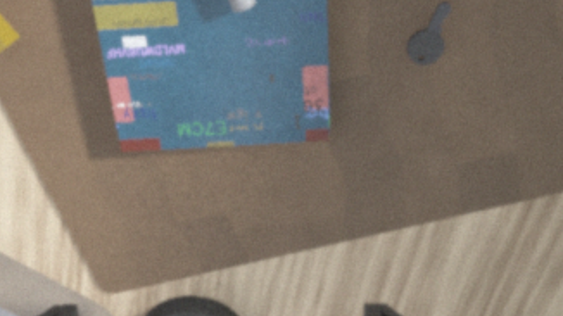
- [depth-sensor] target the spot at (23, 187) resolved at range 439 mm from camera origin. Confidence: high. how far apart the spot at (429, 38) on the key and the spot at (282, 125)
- 108 mm.
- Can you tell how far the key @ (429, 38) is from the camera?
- 383 mm.
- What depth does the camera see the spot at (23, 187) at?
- 439 mm.
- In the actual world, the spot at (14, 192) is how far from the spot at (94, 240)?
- 67 mm.
